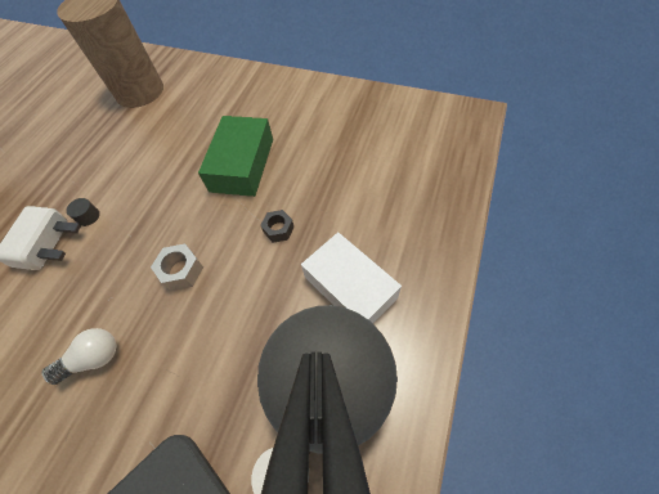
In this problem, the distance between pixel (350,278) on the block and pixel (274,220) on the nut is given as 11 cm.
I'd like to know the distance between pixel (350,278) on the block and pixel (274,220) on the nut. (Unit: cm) 11 cm.
